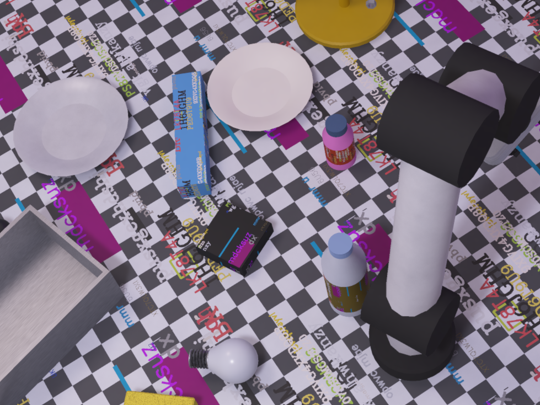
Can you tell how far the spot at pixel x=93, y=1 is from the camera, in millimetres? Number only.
1788

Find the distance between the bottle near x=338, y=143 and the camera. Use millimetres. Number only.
1512

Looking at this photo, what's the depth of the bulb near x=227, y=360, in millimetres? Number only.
1393

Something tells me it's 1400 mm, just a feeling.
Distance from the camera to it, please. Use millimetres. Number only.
1393

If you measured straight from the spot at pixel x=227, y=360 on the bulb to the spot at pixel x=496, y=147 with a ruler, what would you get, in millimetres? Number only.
432

